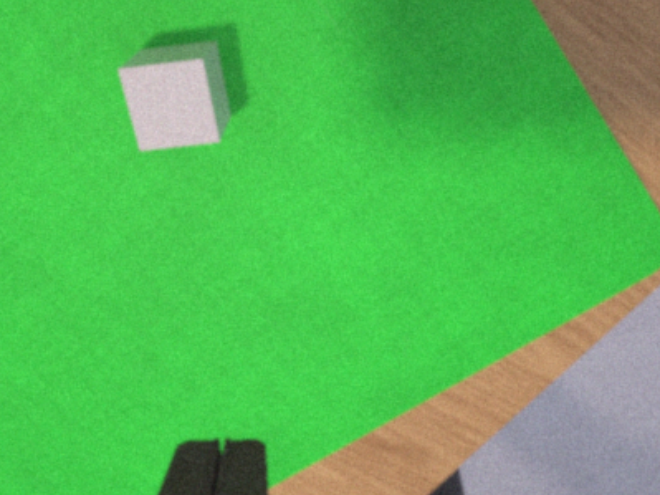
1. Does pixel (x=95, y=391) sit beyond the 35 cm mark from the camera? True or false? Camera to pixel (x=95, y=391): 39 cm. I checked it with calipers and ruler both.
true
